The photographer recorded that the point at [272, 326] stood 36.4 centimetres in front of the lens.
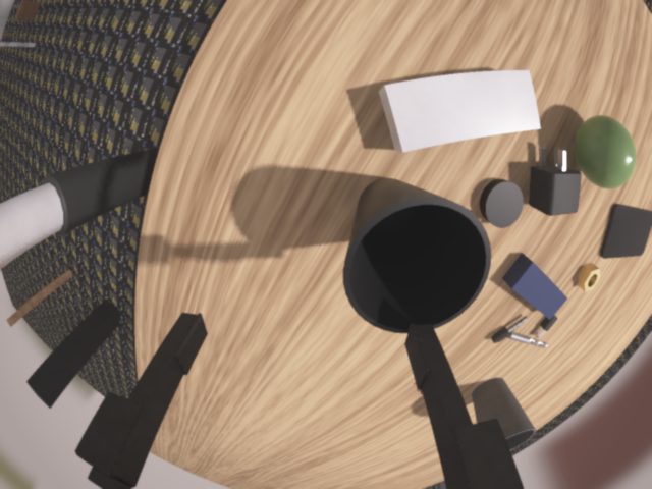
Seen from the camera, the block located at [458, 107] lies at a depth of 19.5 centimetres.
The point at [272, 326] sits 36.4 centimetres from the camera.
